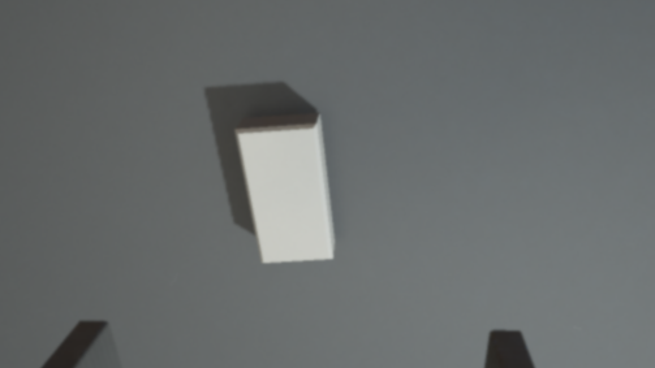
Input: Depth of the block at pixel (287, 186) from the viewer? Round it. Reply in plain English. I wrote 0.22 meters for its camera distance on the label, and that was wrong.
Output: It's 0.19 meters away.
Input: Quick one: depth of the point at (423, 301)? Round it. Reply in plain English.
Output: 0.23 meters or so.
